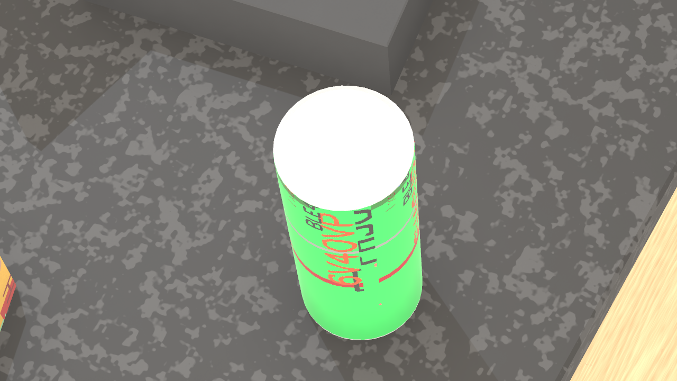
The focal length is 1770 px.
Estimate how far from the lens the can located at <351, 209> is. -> Approximately 65 centimetres.
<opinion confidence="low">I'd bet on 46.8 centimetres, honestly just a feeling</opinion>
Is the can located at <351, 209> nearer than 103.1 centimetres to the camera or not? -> Yes.
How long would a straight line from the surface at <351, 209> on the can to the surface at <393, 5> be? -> Approximately 16.8 centimetres.
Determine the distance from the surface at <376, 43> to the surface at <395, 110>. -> Approximately 12.4 centimetres.
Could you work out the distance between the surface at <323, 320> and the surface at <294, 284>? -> Approximately 3.1 centimetres.
